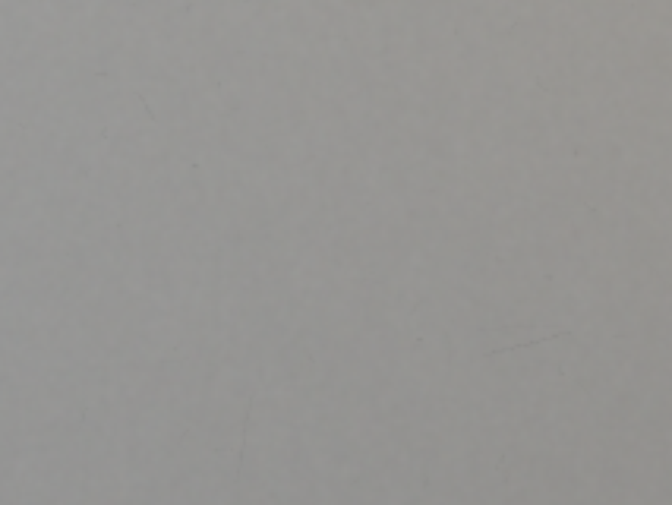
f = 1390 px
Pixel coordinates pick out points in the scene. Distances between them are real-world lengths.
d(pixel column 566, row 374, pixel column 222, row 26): 5.8 inches
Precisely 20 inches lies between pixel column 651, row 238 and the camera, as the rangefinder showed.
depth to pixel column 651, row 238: 20 inches
